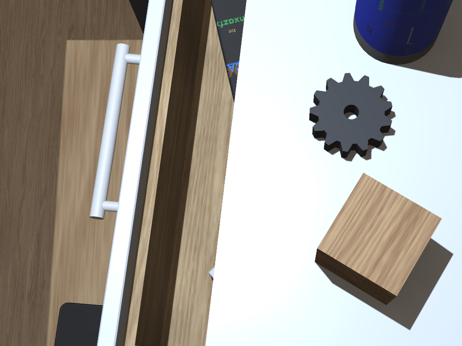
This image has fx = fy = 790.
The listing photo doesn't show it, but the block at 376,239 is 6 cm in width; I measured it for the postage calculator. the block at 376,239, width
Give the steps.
True size ~ 6.0 cm (given)
No estimate is needed, so the answer is 6.0 cm.
